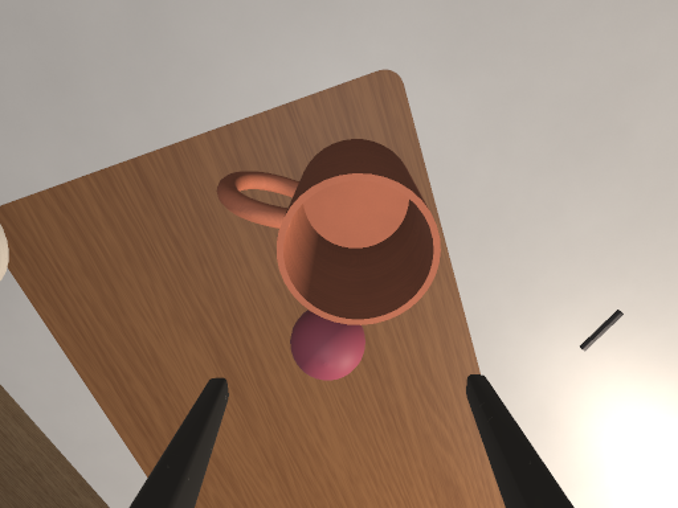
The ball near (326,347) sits 27.1 centimeters from the camera.
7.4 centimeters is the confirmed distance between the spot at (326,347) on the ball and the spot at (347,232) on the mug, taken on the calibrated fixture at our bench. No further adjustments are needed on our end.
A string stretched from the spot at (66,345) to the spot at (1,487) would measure 195 centimeters.
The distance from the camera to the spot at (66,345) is 33.8 centimeters.
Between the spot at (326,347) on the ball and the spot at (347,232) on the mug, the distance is 7.4 centimeters.
